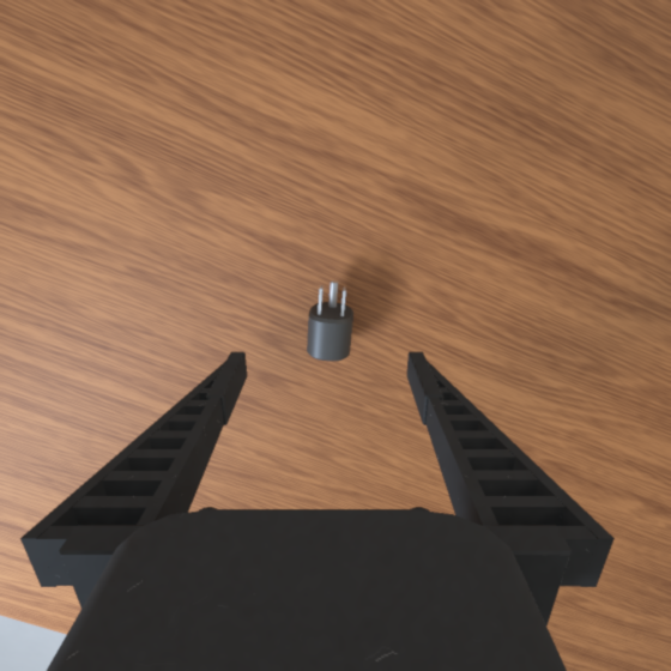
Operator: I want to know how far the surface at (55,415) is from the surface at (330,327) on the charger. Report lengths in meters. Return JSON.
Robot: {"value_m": 0.223}
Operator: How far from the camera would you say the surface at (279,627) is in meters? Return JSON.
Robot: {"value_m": 0.045}
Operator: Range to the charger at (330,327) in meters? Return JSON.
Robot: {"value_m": 0.216}
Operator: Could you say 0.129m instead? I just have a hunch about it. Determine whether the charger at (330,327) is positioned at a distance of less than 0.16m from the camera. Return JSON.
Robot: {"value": false}
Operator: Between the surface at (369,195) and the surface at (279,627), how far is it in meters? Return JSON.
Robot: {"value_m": 0.202}
